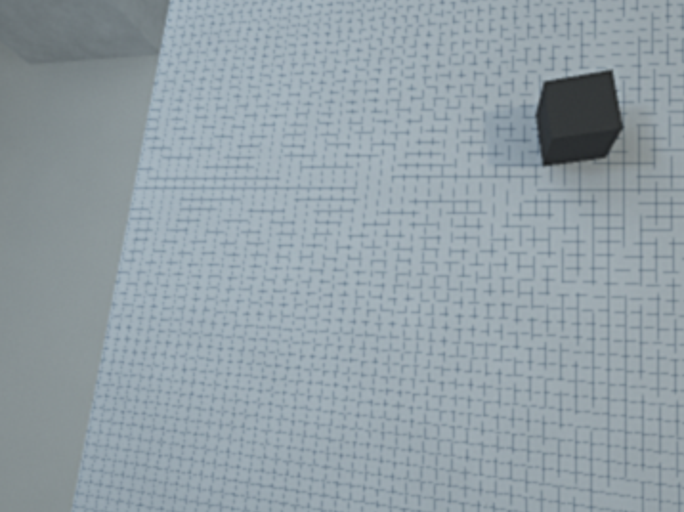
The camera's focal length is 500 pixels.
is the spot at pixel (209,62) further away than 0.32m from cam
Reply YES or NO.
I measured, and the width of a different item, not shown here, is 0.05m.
YES
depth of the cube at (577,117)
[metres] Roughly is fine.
around 0.36m
